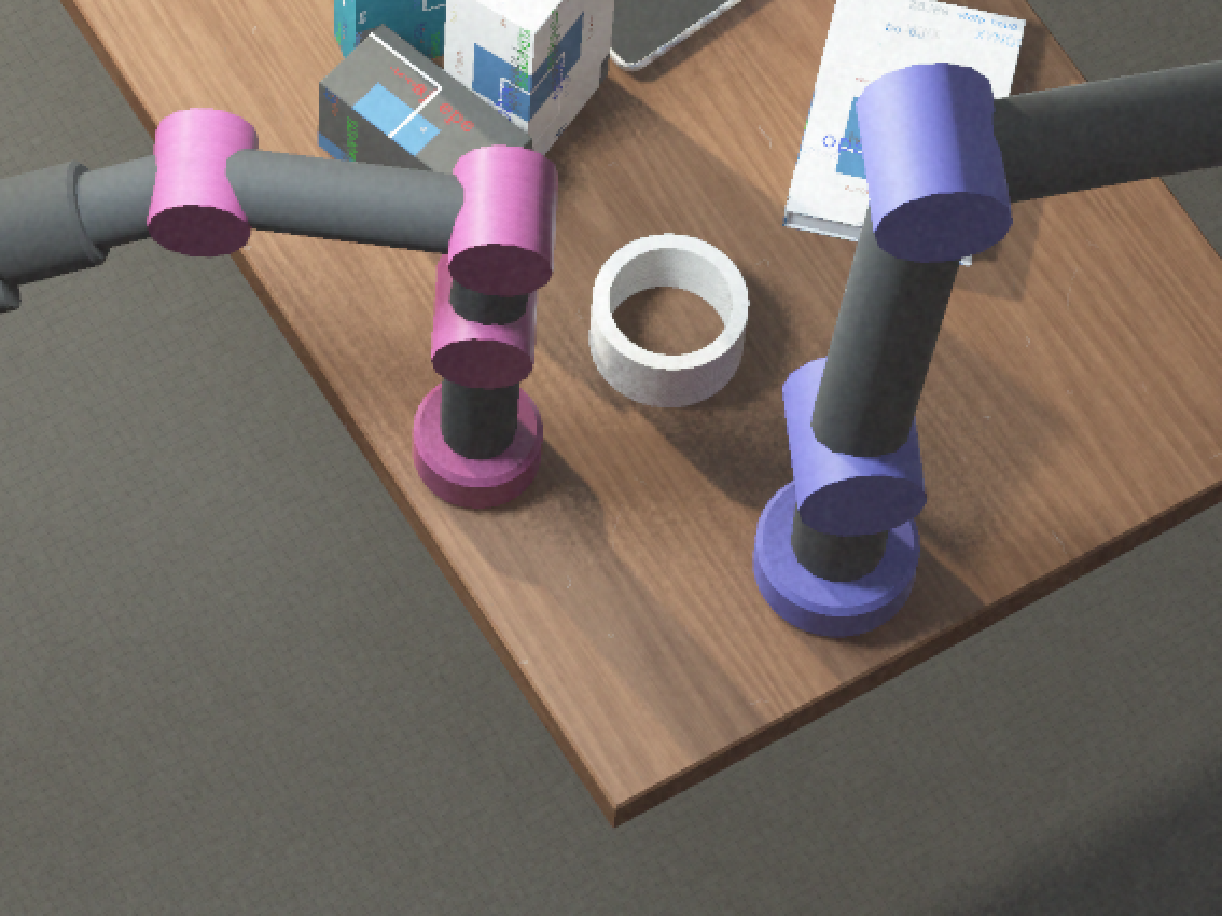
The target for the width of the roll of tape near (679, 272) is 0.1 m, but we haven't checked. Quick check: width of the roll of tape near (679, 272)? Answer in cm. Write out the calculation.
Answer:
Distance: about 389.3 cm
Opposite edges: (591, 314), (743, 327)
Size in pixels = sqrt((743 - 591)^2 + (327 - 314)^2) = 153 px
Focal length: about 6390 px
Physical size = distance * size in pixels / focal length = 389.3 * 153 / 6390 = 9.3 cm
